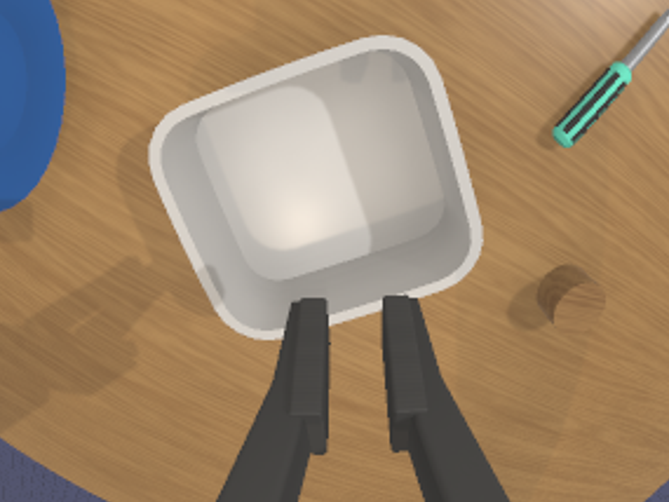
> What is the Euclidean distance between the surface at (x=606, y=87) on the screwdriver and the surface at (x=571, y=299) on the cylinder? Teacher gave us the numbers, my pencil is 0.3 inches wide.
around 5.4 inches
